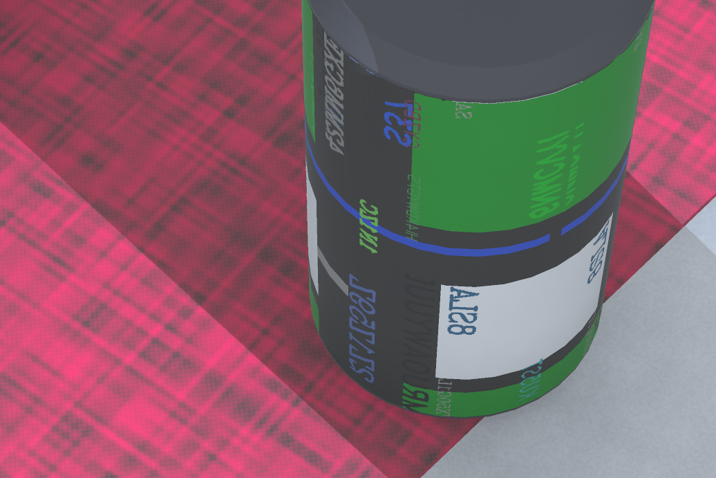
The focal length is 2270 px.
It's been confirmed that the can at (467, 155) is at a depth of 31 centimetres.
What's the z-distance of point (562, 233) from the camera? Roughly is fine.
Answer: 33 centimetres
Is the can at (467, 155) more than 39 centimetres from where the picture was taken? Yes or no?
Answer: no
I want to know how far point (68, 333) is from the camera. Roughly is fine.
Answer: 38 centimetres
